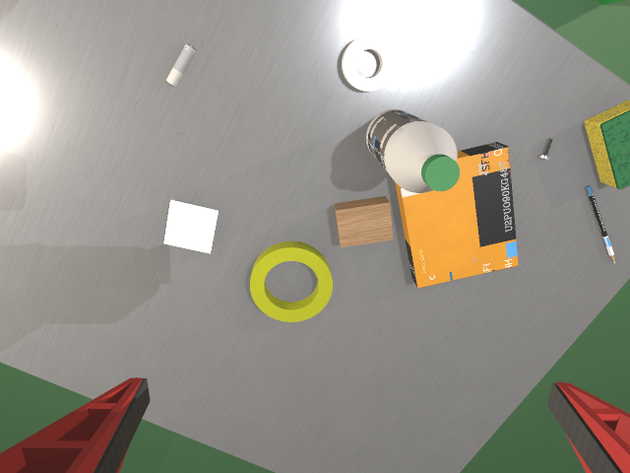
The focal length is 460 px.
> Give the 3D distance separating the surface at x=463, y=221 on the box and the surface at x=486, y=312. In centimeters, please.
17.6 centimetres
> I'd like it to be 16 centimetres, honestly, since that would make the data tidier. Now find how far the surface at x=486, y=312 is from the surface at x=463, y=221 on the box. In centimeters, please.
17.6 centimetres
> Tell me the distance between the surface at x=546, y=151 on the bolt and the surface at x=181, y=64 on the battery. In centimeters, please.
47.4 centimetres
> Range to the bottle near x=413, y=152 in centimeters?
42.5 centimetres
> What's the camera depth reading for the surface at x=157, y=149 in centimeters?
59.5 centimetres
